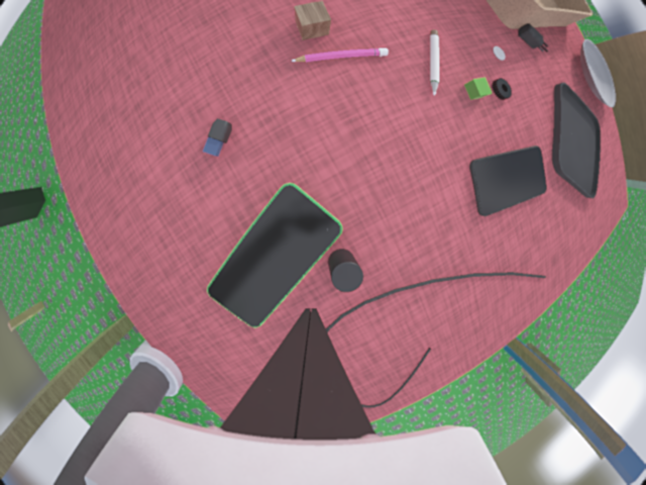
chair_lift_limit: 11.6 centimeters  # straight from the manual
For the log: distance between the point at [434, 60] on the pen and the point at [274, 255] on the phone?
28.3 centimeters
